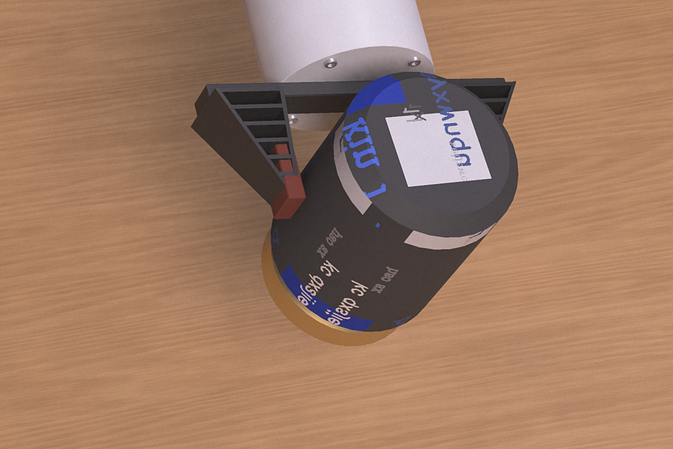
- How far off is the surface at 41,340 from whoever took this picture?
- approximately 120.6 centimeters
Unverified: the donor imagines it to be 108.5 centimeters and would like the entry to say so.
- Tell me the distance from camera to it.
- approximately 120.6 centimeters
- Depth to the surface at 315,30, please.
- approximately 102 centimeters
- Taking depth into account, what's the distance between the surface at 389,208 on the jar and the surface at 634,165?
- approximately 30.8 centimeters
